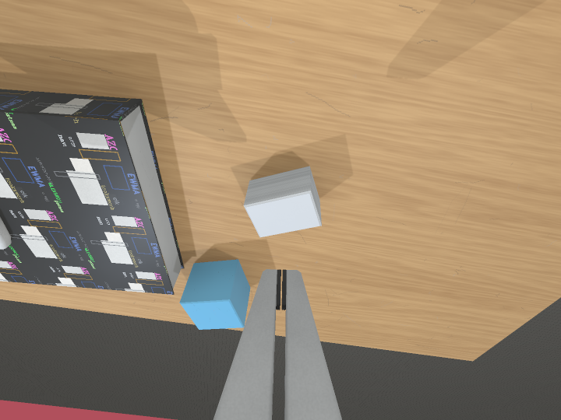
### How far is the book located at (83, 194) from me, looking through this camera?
That's 18.2 centimetres.

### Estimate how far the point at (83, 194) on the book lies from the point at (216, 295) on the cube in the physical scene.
11.6 centimetres

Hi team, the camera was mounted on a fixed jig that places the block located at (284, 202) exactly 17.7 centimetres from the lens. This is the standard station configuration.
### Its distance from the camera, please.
17.7 centimetres from the camera.

